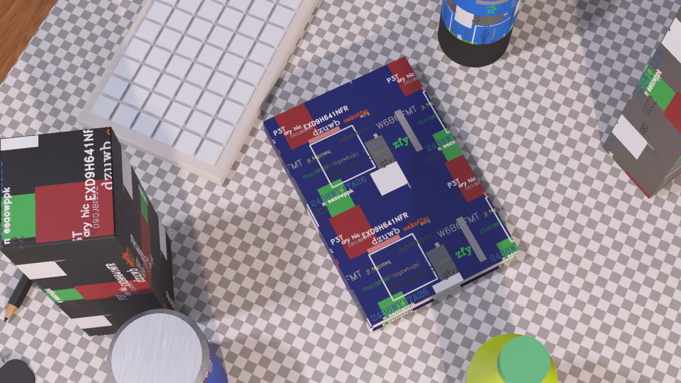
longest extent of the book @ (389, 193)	7.4 inches
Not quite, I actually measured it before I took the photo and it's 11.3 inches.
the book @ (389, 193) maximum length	11.3 inches
